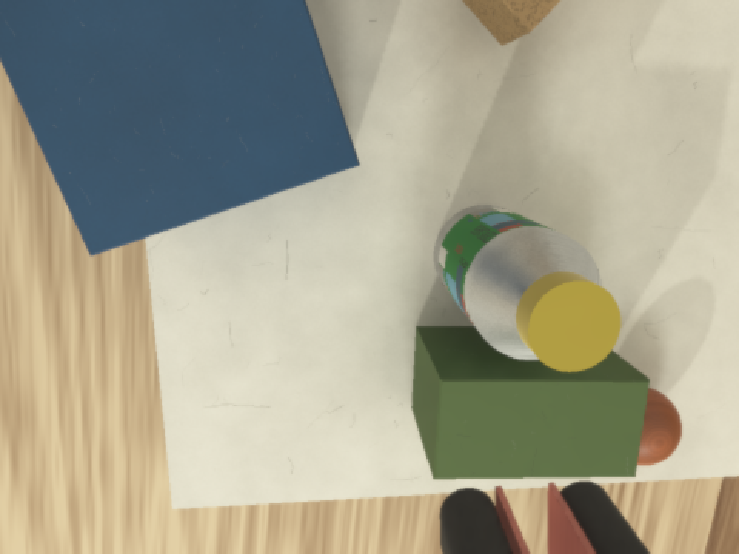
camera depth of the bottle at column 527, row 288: 20.4 centimeters
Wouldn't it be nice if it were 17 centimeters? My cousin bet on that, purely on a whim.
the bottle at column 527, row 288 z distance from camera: 20.4 centimeters
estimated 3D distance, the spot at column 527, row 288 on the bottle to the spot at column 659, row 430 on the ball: 14.2 centimeters
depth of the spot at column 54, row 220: 29 centimeters
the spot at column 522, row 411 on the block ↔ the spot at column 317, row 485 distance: 13.2 centimeters
